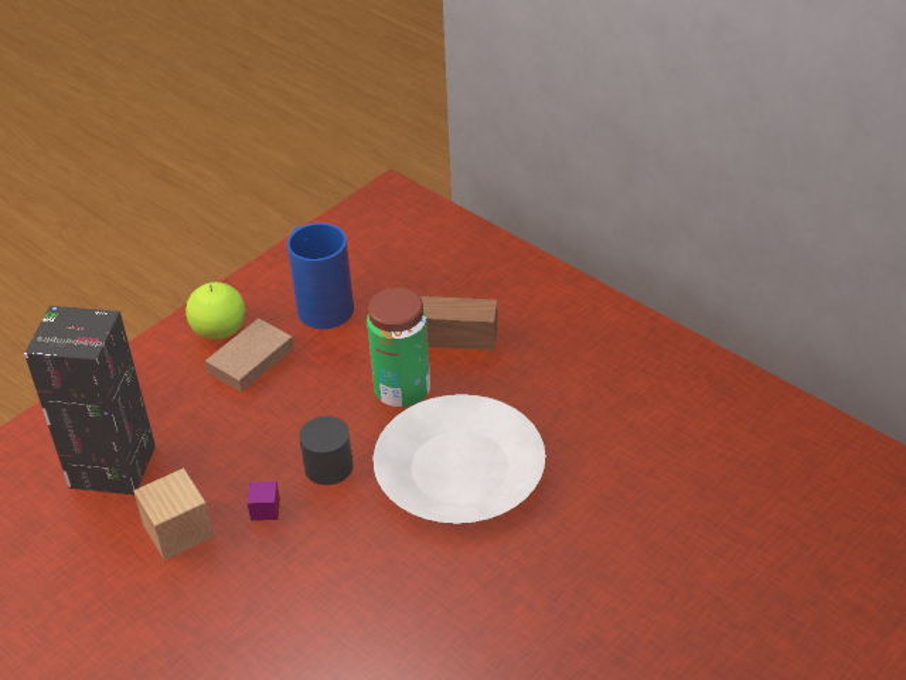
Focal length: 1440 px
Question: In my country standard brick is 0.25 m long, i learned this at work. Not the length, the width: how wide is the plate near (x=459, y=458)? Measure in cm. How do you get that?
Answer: Depth ≈ 151.0 cm
Edges: (374, 458), (544, 458)
Size in pixels = 544 − 374 = 170 px
True size = depth × size in pixels / focal length = 151.0 × 170 / 1440 = 17.8 cm
